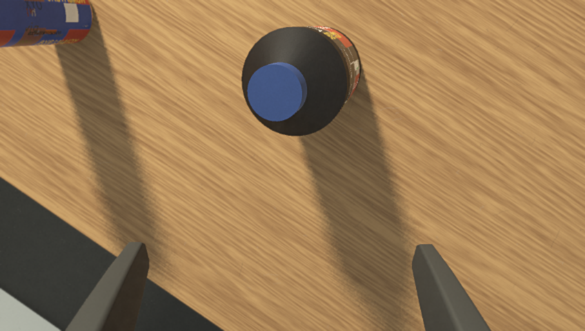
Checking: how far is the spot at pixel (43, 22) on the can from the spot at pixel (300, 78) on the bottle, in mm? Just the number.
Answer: 232
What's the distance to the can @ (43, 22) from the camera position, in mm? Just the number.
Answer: 338
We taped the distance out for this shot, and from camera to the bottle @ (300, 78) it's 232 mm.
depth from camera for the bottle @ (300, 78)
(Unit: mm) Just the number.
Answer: 232
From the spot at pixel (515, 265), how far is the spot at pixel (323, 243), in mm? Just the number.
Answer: 164
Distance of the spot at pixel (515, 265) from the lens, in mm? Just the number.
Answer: 371
